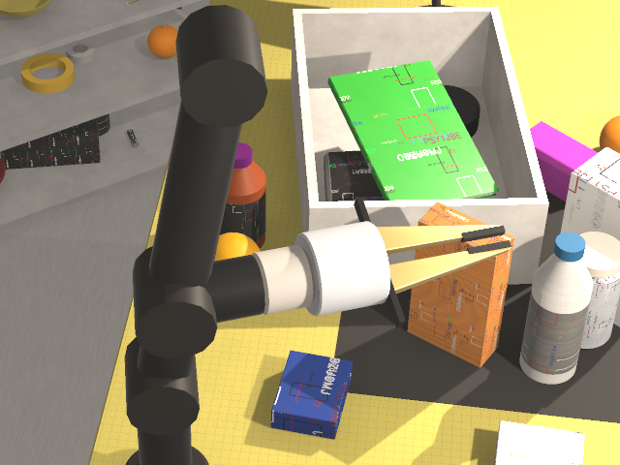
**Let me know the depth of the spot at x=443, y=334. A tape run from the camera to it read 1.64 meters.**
1.64 meters

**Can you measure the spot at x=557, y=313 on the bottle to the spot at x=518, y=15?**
0.69 meters

